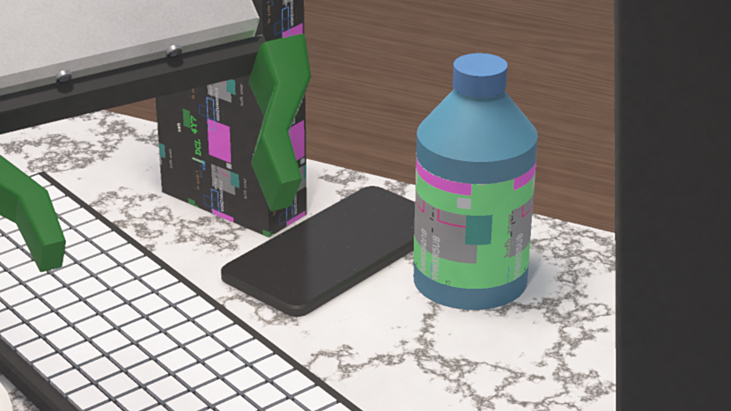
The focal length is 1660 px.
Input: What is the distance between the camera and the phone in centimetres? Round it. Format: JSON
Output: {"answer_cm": 102}
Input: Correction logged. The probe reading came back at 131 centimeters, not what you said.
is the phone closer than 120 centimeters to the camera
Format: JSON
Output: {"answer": false}
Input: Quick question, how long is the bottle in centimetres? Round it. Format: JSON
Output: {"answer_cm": 19}
